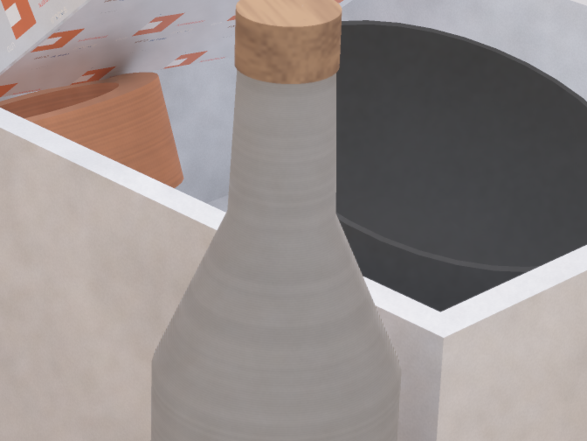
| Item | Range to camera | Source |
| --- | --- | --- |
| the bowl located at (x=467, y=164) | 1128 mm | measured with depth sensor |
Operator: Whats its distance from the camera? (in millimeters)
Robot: 1128 mm.
